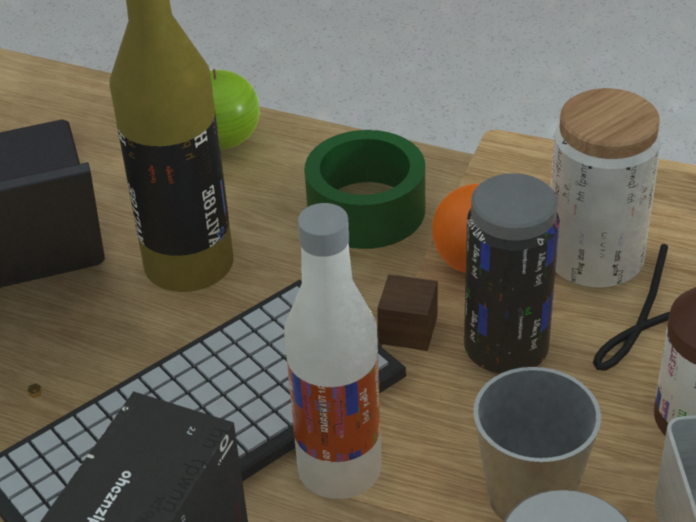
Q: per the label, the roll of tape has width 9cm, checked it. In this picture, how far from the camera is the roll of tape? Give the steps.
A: True size: about 9.0 cm, as given
Endpoints: (306, 189), (425, 189)
Apparent size = 425 - 306 = 119 px
Focal length: about 1380 px
Distance = focal length * true size / apparent size = 1380 * 9.0 / 119 = 104.4 cm
